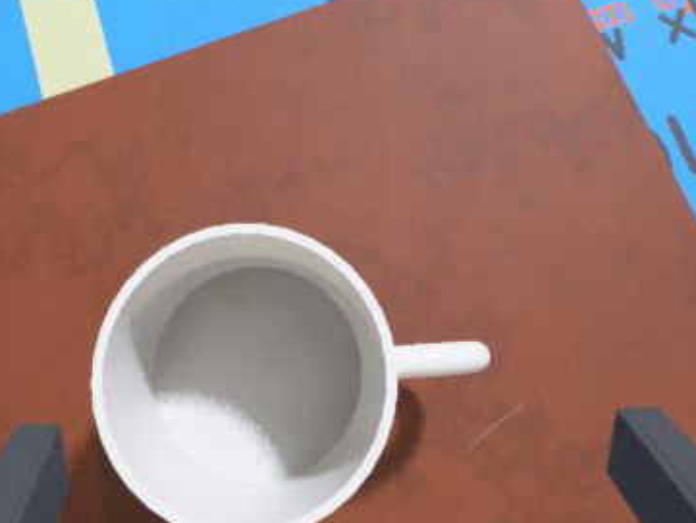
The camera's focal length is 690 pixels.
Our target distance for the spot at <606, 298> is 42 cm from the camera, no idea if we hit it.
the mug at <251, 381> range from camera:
28.5 cm
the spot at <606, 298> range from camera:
30.5 cm
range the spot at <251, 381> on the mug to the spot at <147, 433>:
5.3 cm
